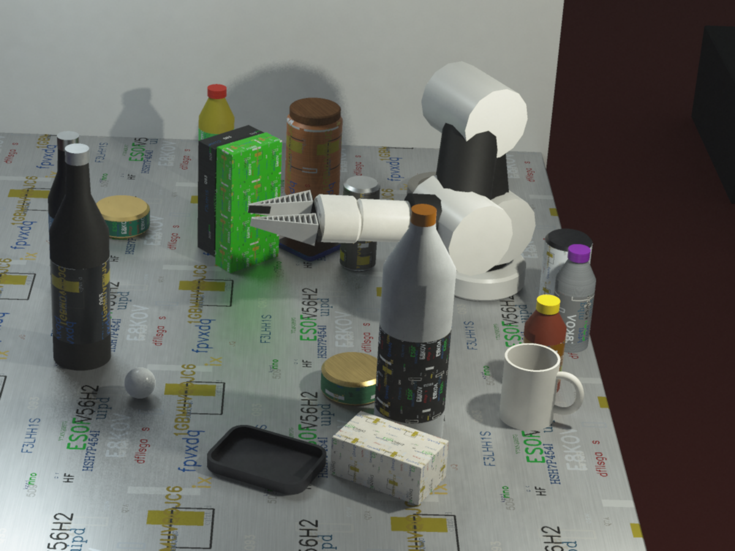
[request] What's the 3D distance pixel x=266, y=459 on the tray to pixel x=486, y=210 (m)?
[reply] Between pixel x=266, y=459 on the tray and pixel x=486, y=210, the distance is 0.46 metres.
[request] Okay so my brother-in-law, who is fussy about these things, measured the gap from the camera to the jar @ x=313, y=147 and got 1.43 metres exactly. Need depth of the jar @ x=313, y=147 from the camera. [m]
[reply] Seen from the camera, the jar @ x=313, y=147 lies at a depth of 1.43 metres.
